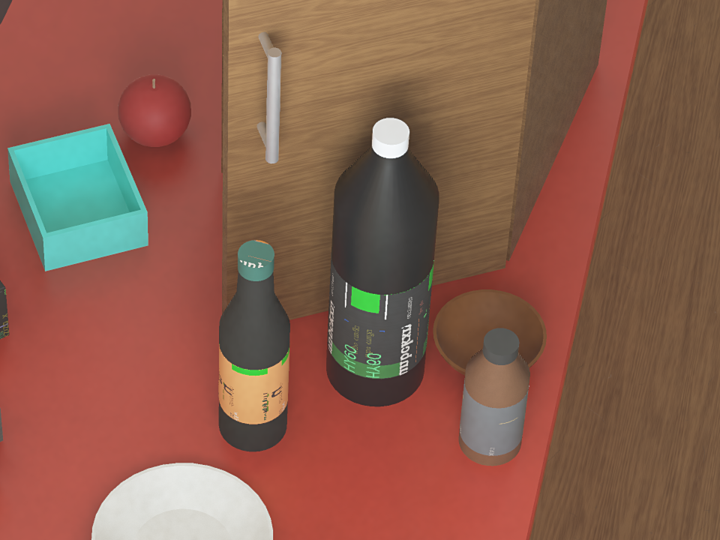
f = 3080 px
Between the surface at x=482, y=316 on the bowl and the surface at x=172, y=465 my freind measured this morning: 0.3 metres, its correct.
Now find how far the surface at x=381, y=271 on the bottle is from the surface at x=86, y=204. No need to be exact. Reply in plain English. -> In the real scene, the surface at x=381, y=271 on the bottle and the surface at x=86, y=204 are separated by 0.4 metres, point to point.
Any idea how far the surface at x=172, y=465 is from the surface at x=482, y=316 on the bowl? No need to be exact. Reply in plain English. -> In the real scene, the surface at x=482, y=316 on the bowl and the surface at x=172, y=465 are separated by 0.3 metres, point to point.
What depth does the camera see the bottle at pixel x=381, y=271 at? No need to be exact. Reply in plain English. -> The bottle at pixel x=381, y=271 is at a depth of 2.3 metres.
